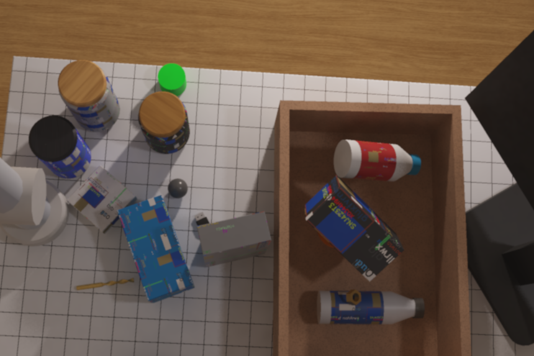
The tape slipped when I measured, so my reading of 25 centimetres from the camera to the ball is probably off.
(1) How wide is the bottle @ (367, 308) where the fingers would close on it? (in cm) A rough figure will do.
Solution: 5 centimetres
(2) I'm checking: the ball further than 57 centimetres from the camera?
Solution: yes
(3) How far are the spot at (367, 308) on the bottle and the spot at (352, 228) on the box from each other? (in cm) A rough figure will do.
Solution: 15 centimetres
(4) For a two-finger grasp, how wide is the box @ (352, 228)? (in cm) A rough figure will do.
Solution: 7 centimetres
